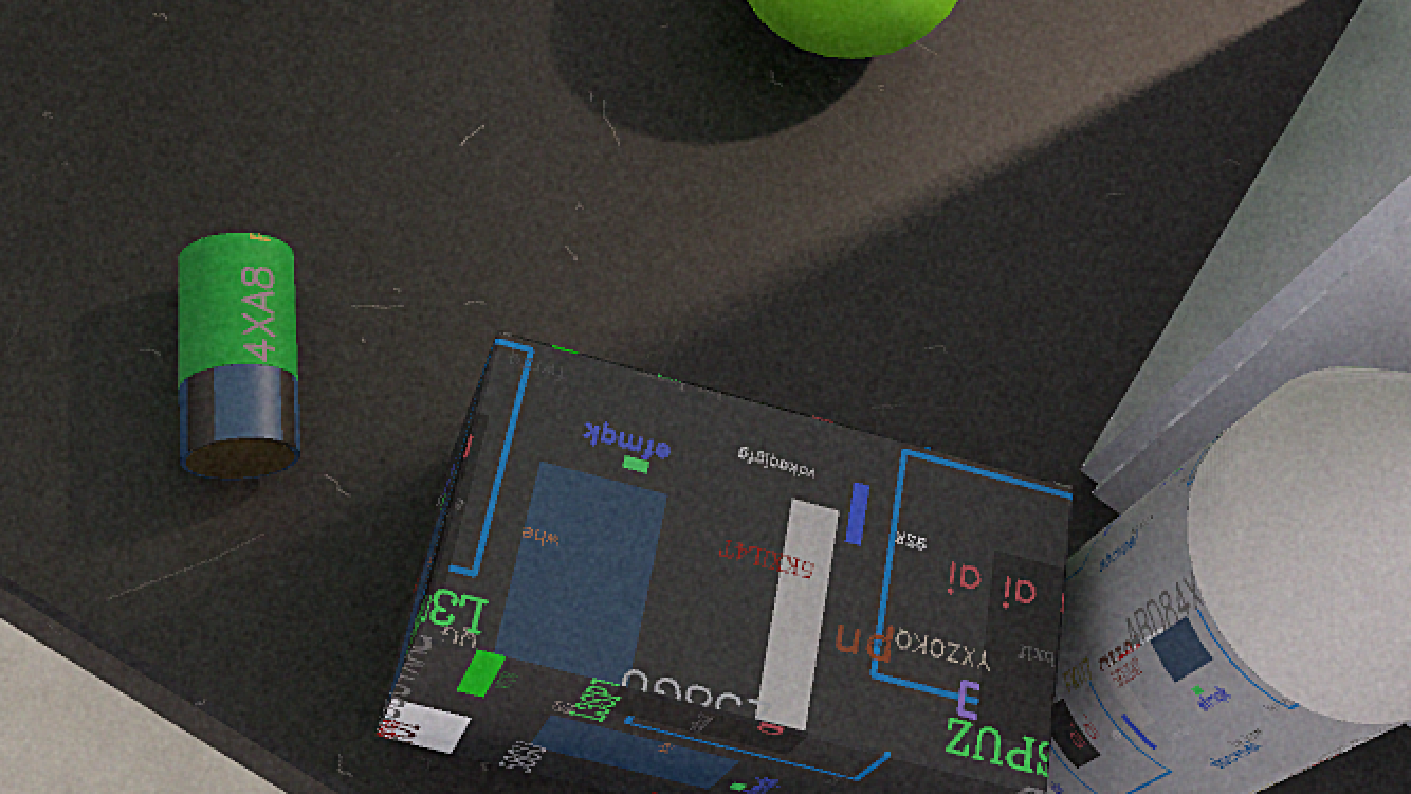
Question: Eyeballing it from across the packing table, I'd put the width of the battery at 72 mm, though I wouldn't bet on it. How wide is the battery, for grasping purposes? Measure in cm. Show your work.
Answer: Depth ≈ 45.4 cm
Edge pixels: (181, 356), (295, 354)
Size in pixels = sqrt((295 - 181)^2 + (356 - 354)^2) = 114 px
Focal length ≈ 2040 px
Real size = depth * size in pixels / focal length = 45.4 * 114 / 2040 = 2.5 cm
